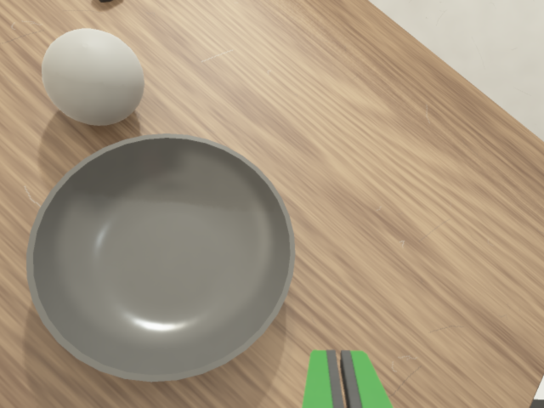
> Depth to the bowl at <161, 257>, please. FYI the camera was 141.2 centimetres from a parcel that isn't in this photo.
It's 25.5 centimetres away.
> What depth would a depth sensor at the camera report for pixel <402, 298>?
Roughly 27.6 centimetres from the viewpoint.
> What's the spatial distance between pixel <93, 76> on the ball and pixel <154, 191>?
Roughly 7.3 centimetres.
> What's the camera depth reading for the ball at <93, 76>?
24 centimetres, roughly.
